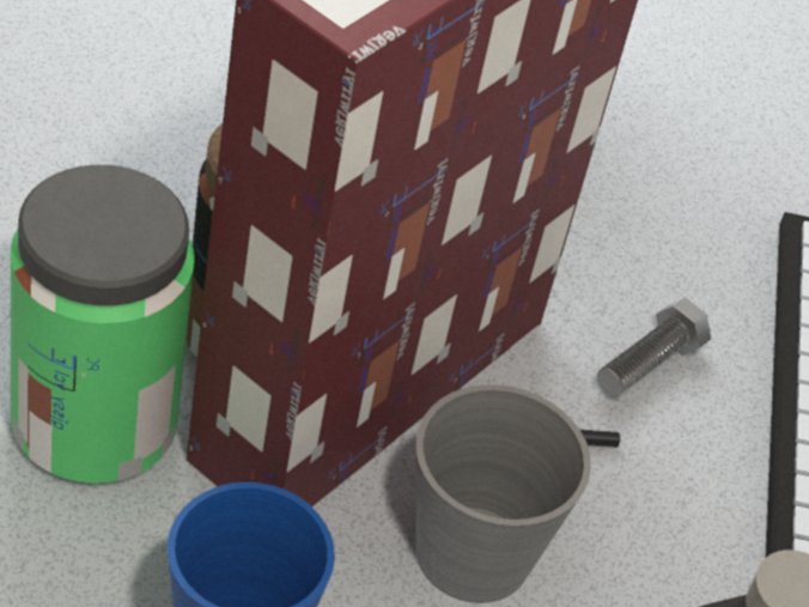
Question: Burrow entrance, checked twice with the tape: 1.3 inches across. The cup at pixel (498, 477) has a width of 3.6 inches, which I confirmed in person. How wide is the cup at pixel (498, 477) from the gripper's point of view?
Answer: 3.6 inches.

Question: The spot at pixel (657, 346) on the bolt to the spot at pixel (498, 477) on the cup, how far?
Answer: 6.3 inches.

